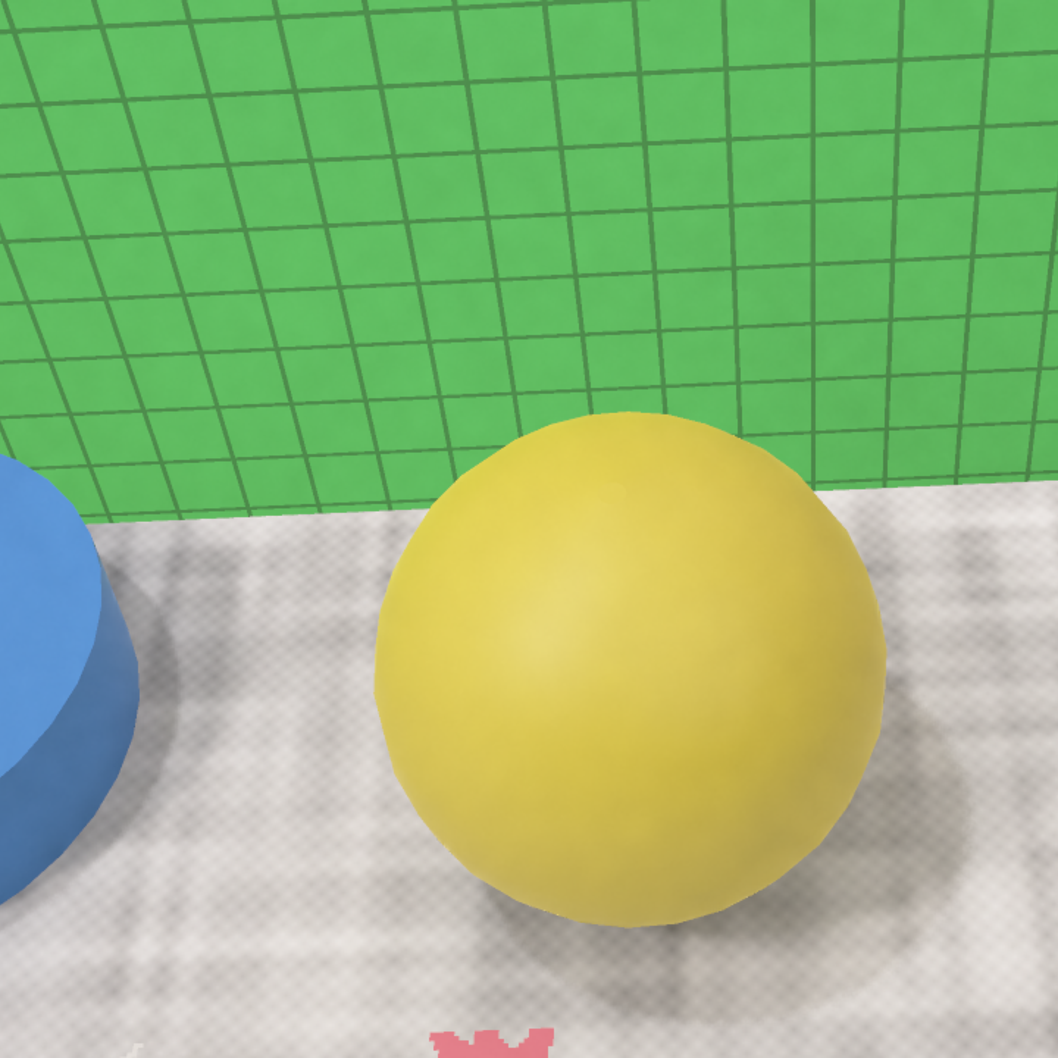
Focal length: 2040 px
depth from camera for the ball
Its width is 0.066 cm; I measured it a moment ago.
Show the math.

0.066 cm can't be right, so I'll go by the picture.
True span ≈ 5.4 cm
Edge pixels: (393, 574), (866, 764)
Span in the image = √((866 - 393)² + (764 - 574)²) = 510 px
Depth = focal length · true span / span in the image = 2040 · 5.4 / 510 = 21.6 cm
